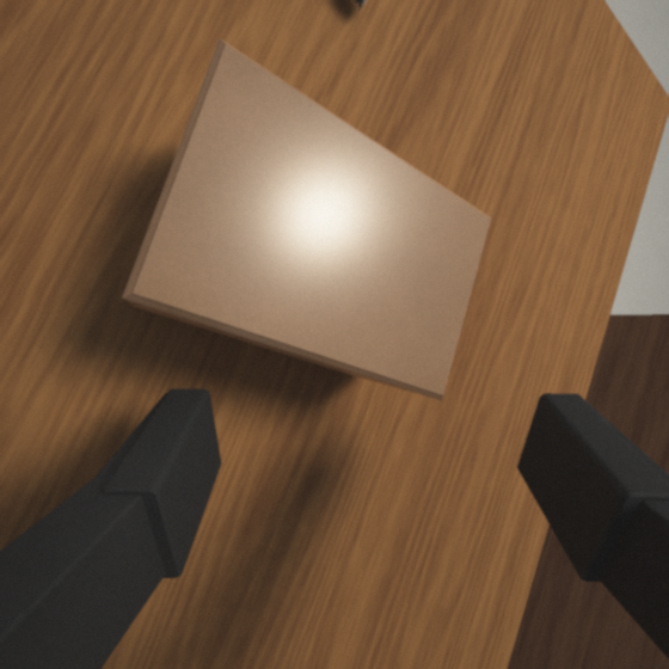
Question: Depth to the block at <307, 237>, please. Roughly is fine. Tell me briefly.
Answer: Maybe 8 centimeters.

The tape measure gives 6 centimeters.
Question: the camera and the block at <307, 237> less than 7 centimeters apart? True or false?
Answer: True

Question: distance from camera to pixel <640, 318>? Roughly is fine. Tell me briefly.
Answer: 39 centimeters.

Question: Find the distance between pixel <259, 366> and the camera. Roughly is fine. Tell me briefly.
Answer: The camera is 9 centimeters from pixel <259, 366>.

